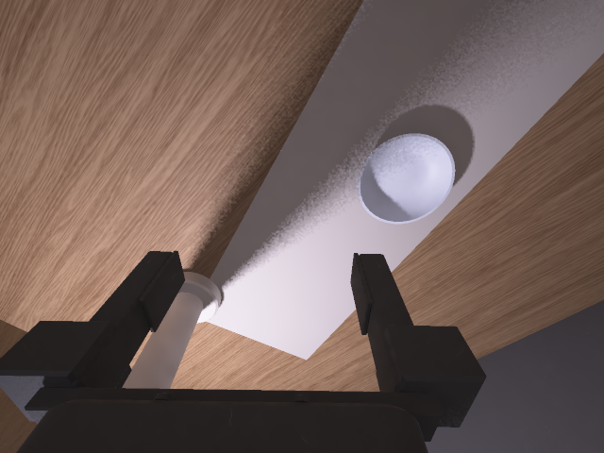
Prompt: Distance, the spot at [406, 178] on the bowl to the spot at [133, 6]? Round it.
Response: 32 cm

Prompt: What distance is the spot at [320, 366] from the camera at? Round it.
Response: 52 cm

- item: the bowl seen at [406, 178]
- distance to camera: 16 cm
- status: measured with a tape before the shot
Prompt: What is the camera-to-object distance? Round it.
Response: 16 cm

